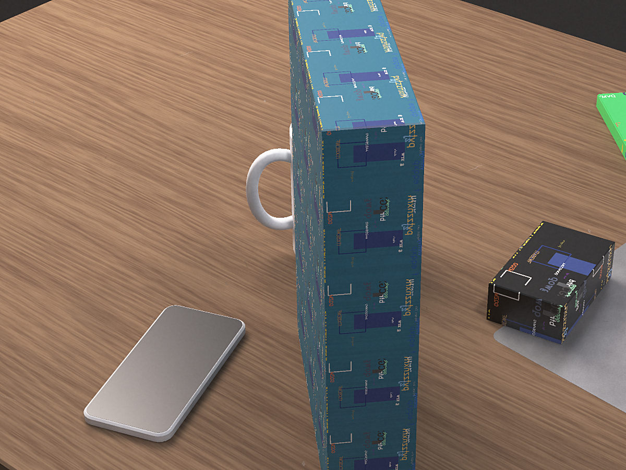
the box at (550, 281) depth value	107.7 cm
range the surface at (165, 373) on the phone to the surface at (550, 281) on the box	29.7 cm
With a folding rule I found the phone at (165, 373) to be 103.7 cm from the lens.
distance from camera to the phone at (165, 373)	103.7 cm
